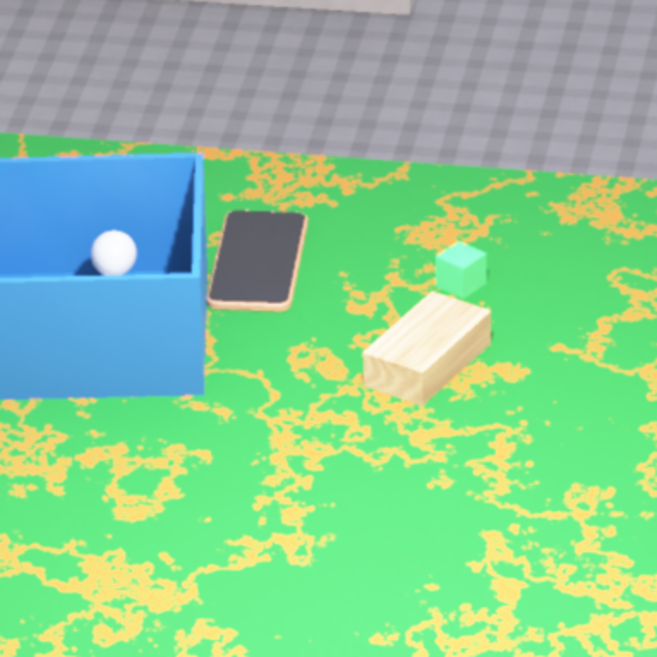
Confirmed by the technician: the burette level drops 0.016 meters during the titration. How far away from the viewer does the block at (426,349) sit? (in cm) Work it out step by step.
True size ~ 6.8 cm
Opposite edges: (401, 320), (453, 377)
Apparent size = sqrt((453 - 401)**2 + (377 - 320)**2) = 77 px
Focal length ~ 4710 px
Distance from the camera = focal length * true size / apparent size = 4710 * 6.8 / 77 = 415.9 cm
